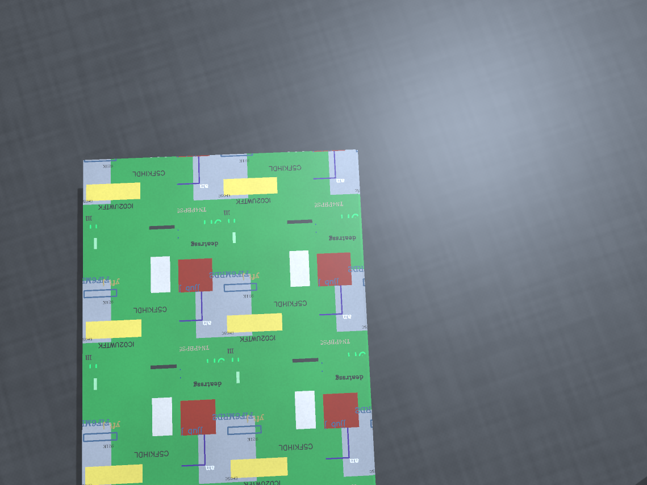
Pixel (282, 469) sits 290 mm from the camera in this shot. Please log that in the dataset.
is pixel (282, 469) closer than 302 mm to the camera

yes

